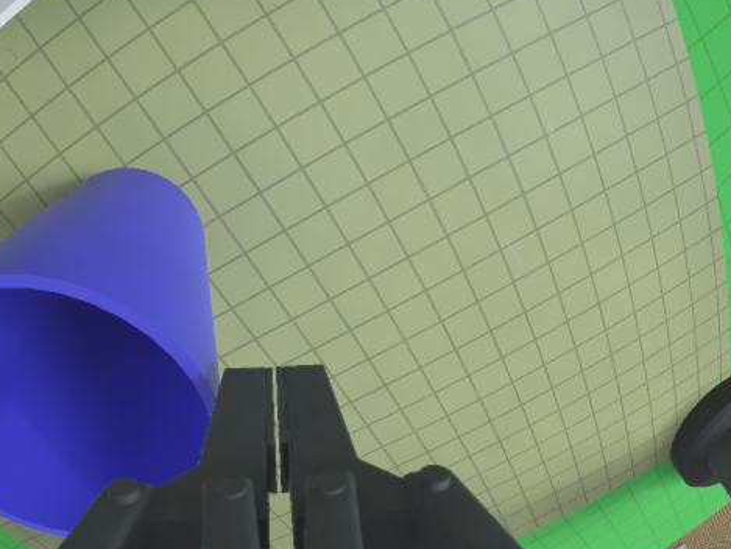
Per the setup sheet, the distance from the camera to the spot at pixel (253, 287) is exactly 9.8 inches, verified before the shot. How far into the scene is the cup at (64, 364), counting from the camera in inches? 7.5 inches from the camera.
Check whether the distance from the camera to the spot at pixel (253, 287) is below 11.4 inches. yes
